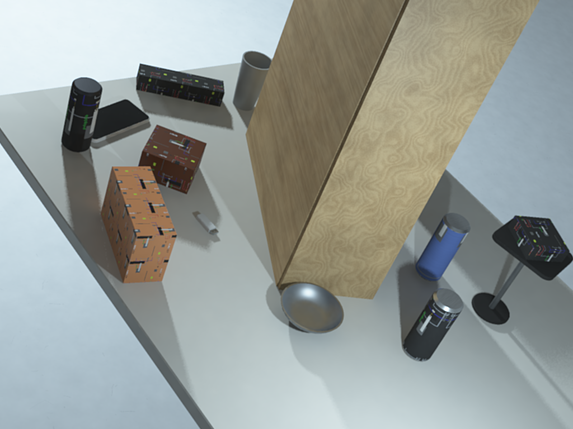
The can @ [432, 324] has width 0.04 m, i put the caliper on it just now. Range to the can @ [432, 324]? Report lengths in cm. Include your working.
Physical size ~ 4.0 cm (your figure)
Edges: (419, 315), (446, 333)
Size in pixels = sqrt((446 - 419)**2 + (333 - 315)**2) = 32 px
Focal length ~ 910 px
Distance = focal length * physical size / size in pixels = 910 * 4.0 / 32 = 113.8 cm
